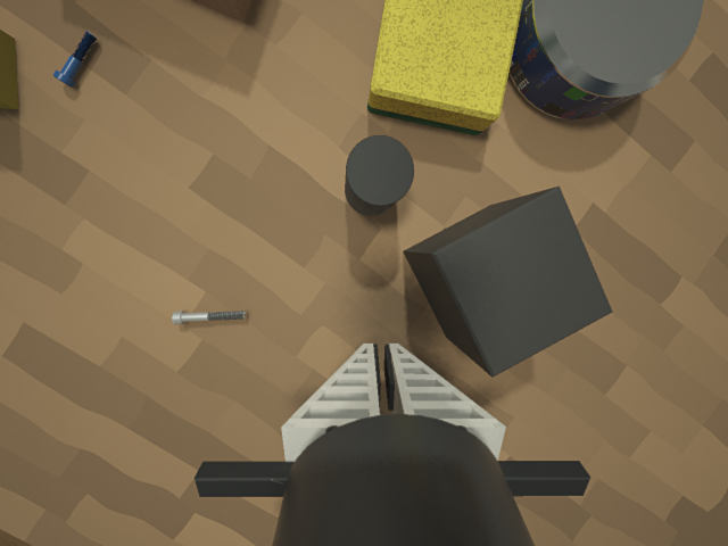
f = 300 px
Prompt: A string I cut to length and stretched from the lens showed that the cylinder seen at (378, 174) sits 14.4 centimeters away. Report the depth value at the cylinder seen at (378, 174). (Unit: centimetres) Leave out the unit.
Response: 14.4

